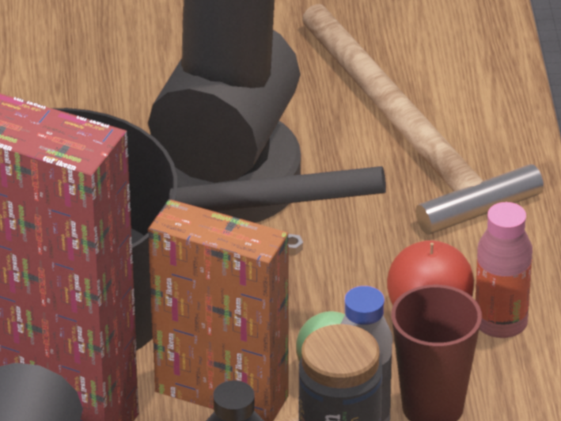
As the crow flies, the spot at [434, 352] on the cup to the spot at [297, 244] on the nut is 0.26 meters.
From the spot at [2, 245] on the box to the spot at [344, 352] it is 0.27 meters.
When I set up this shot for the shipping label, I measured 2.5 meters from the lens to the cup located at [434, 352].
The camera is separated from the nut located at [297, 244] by 2.72 meters.
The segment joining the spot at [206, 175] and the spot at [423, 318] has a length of 0.26 meters.
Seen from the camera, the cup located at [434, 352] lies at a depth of 2.5 meters.
